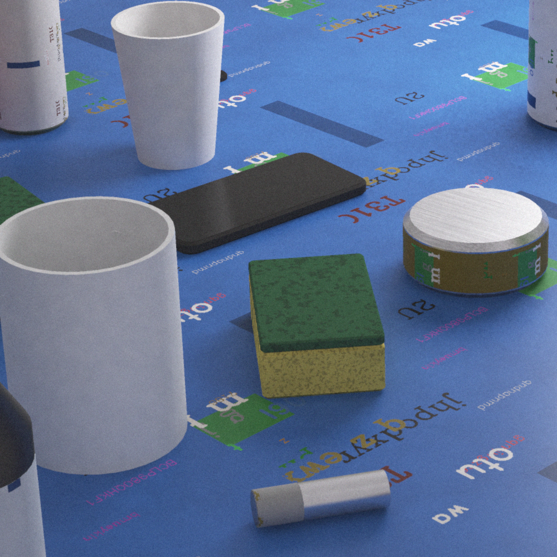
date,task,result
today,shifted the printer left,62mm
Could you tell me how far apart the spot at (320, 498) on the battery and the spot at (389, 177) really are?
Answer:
roughly 407mm
